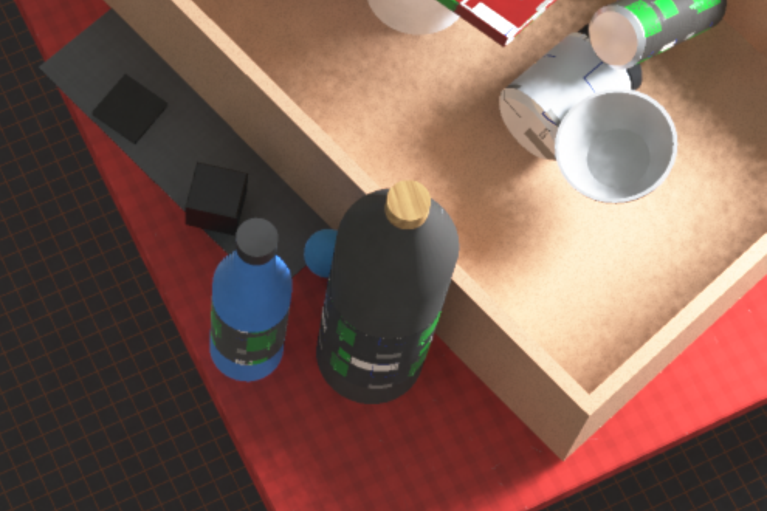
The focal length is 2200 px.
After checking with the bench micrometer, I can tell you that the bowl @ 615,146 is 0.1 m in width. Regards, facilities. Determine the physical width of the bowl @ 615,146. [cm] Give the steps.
Real size = 10.0 cm (given)
Answer: 10.0 cm
